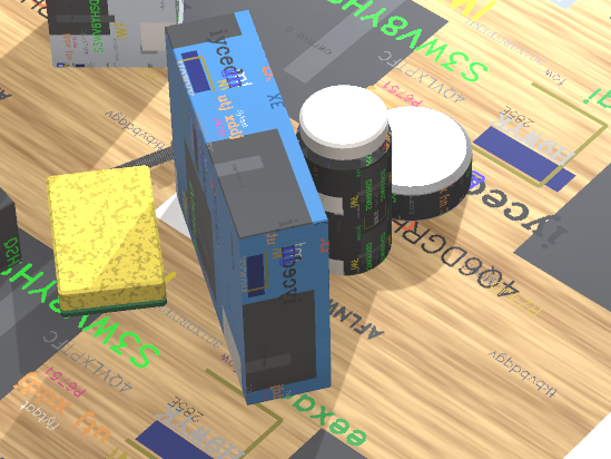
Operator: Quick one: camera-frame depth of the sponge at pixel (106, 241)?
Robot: Roughly 2.1 metres.
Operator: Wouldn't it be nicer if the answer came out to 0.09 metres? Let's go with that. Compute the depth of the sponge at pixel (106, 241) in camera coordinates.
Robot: Roughly 2.1 metres.
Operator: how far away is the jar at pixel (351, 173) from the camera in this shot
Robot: Roughly 2.03 metres.
